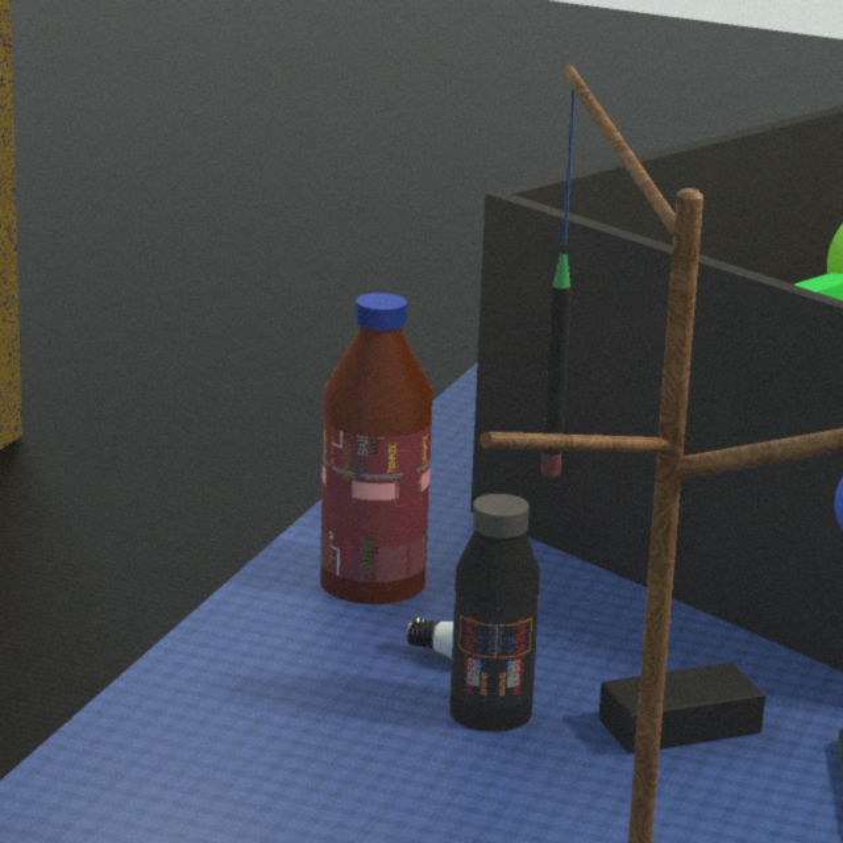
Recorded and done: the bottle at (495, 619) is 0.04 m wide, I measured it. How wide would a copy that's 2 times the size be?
0.08 m
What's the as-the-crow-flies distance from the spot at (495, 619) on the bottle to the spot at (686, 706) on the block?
0.1 m
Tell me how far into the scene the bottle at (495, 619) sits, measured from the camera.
1.19 m
